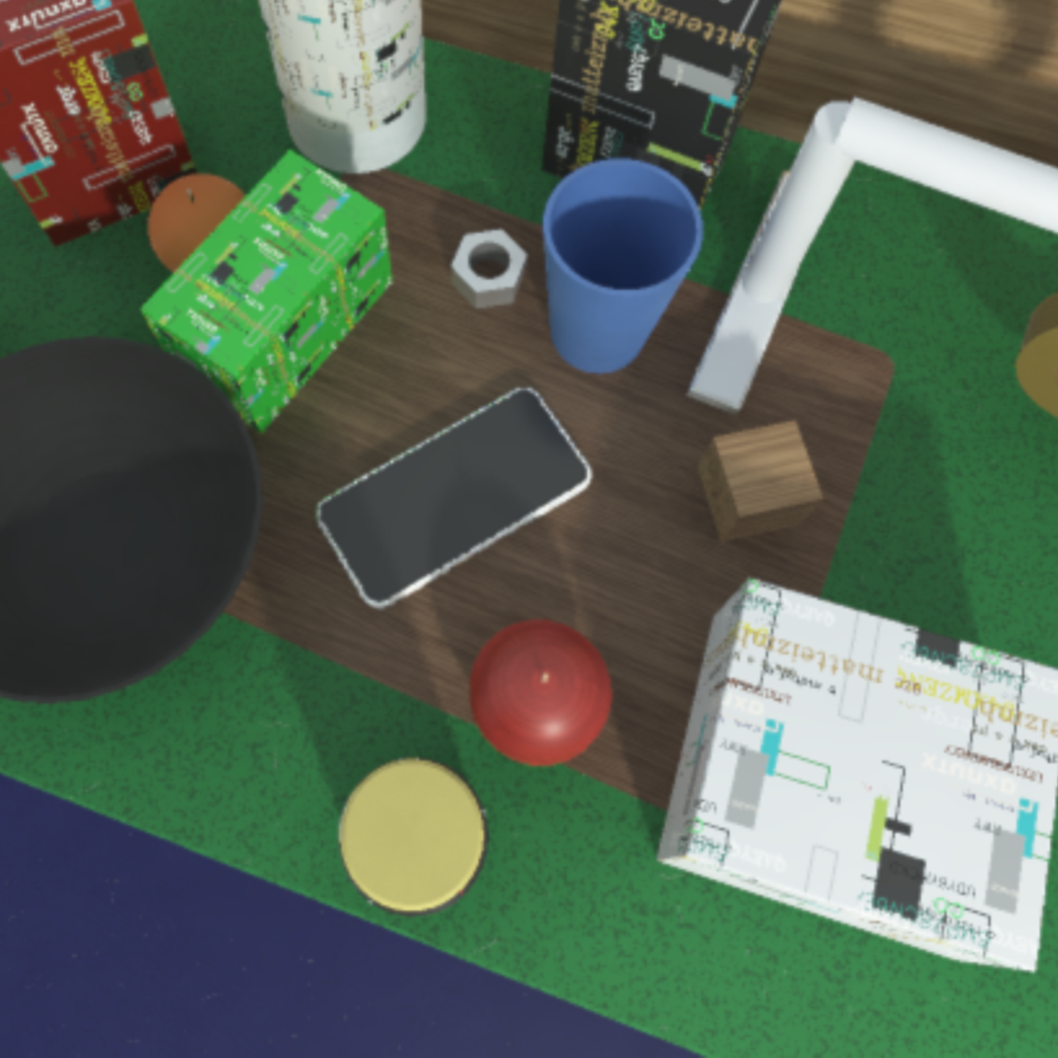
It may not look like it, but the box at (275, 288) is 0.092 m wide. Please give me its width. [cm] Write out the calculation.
True size = 9.2 cm (your figure)
No estimate is needed, so the answer is 9.2 cm.
